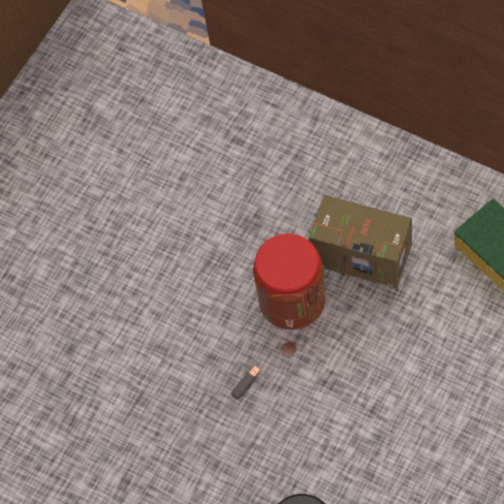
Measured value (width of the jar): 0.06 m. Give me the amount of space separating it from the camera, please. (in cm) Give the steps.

Physical size = 6.0 cm (your figure)
Endpoints: (255, 285), (322, 277)
Size in the image = √((322 - 255)² + (285 - 277)²) = 67 px
Focal length ≈ 1730 px
Depth = focal length × physical size / size in the image = 1730 × 6.0 / 67 = 154.9 cm
